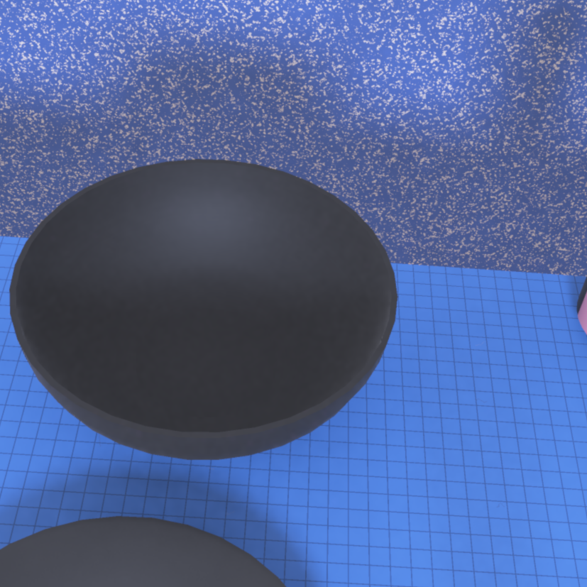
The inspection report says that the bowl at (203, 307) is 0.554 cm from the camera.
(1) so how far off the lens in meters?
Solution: Roughly 0.554 m. The 0.554 cm figure must have the wrong number or unit.
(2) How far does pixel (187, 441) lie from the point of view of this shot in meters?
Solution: 0.425 m
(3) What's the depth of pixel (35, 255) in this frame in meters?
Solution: 0.502 m
